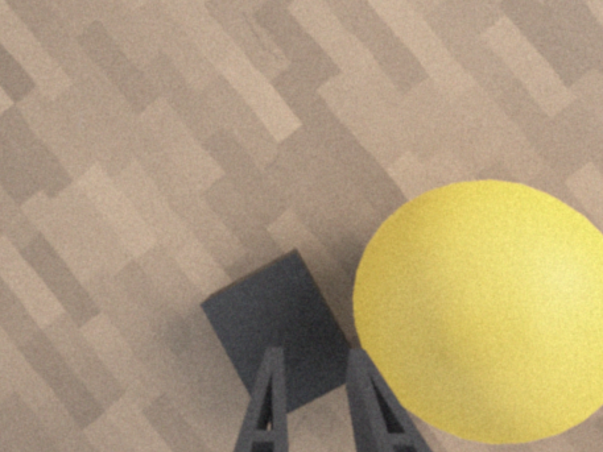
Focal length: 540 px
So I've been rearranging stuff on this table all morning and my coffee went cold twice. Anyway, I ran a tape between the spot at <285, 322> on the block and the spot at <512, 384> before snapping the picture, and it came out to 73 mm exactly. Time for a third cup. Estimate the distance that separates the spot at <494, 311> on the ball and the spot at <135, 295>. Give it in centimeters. 12.9 cm
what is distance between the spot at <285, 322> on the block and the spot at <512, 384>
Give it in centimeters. 7.3 cm
